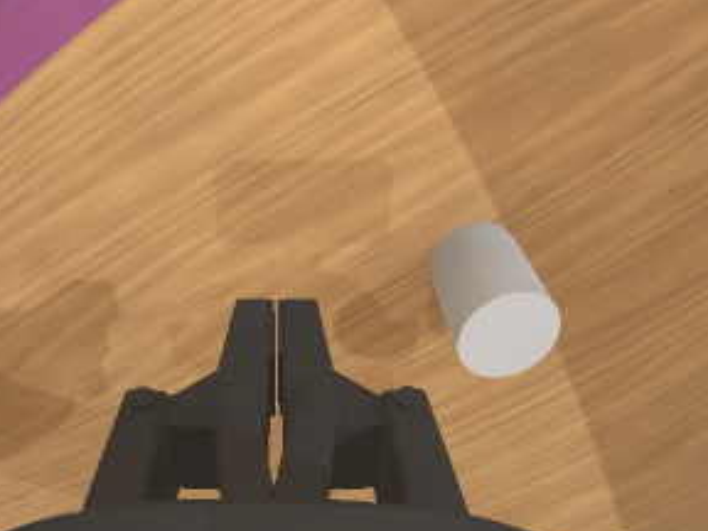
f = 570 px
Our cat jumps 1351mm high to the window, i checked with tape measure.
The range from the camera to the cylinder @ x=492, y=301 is 180mm.
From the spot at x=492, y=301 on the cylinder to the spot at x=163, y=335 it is 139mm.
